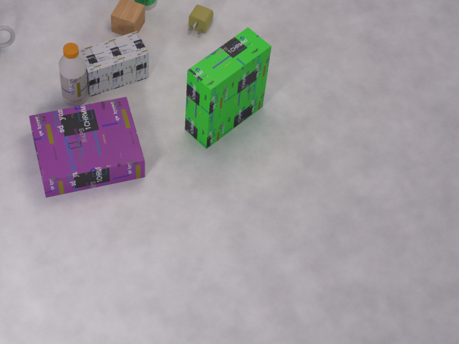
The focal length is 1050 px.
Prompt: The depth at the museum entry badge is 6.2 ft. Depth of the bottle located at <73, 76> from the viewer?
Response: I'd say 6.7 ft.

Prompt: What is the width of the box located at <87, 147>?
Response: That'd be about 0.6 ft.

